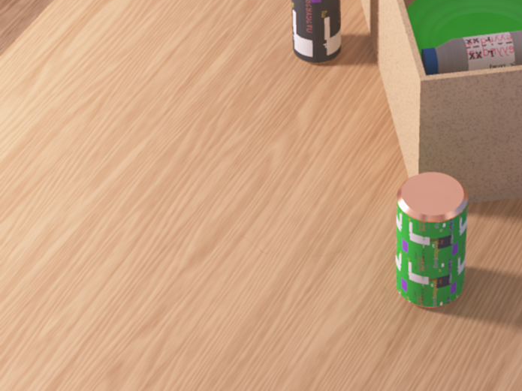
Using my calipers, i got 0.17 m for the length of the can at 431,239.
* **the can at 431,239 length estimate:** 0.17 m.
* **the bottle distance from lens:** 2.71 m.
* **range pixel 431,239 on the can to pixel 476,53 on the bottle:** 0.42 m.
